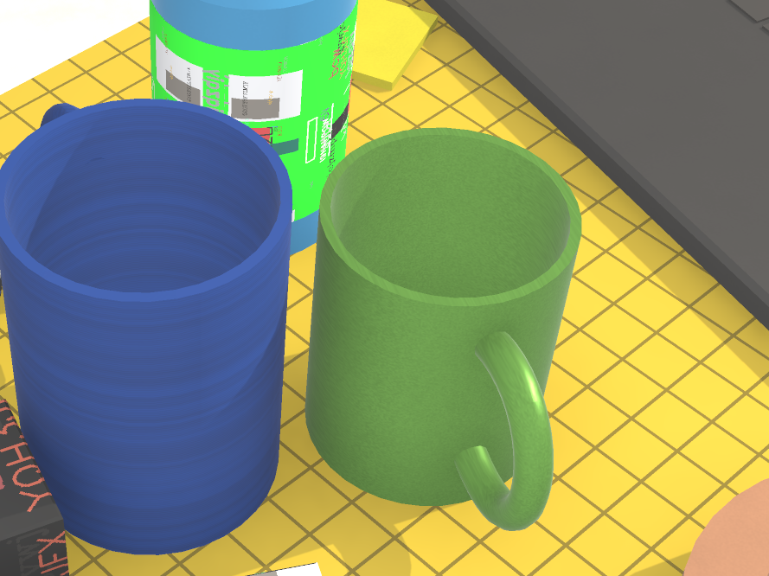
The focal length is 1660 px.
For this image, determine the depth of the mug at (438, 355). Around 43.1cm.
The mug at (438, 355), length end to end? Around 10.7cm.
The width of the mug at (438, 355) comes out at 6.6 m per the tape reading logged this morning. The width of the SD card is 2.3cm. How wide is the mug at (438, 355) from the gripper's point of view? That 6.6 m doesn't fit this picture. I'd estimate 6.6cm.
